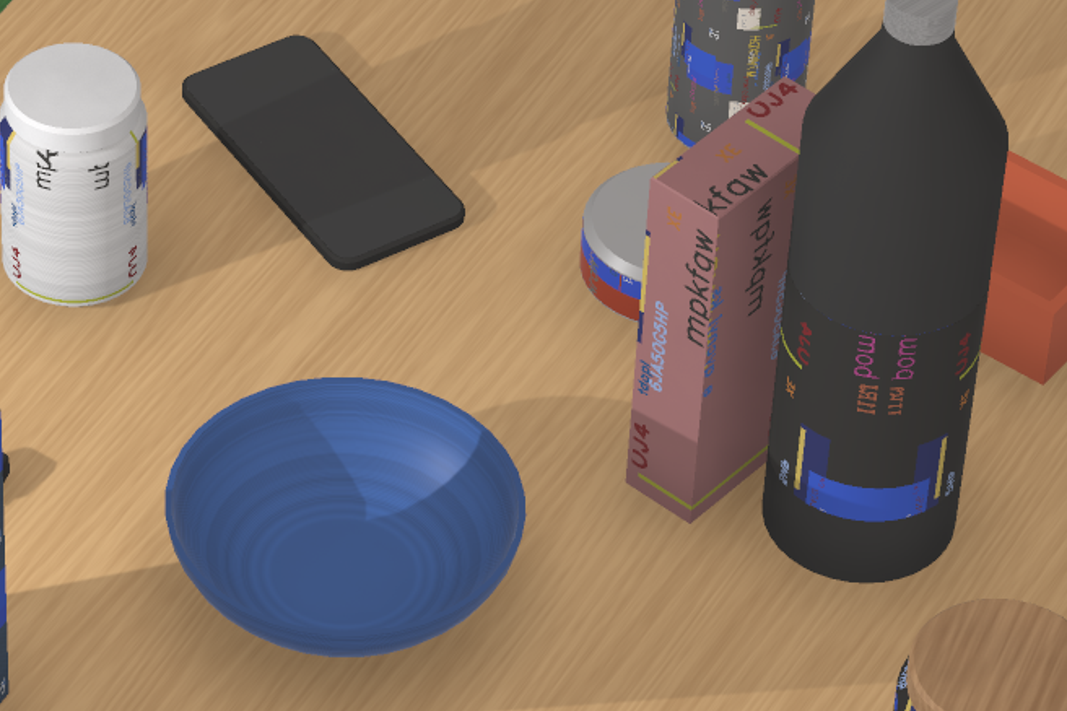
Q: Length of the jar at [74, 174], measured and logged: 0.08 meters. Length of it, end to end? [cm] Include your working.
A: True size ≈ 8.0 cm (your figure)
No estimate is needed, so the answer is 8.0 cm.
